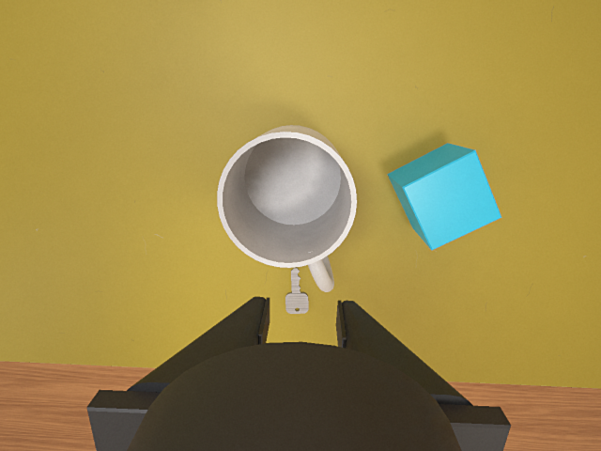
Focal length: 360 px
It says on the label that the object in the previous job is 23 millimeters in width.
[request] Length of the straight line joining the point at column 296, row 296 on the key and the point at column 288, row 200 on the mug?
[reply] 86 millimeters
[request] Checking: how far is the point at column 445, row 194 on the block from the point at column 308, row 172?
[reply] 102 millimeters
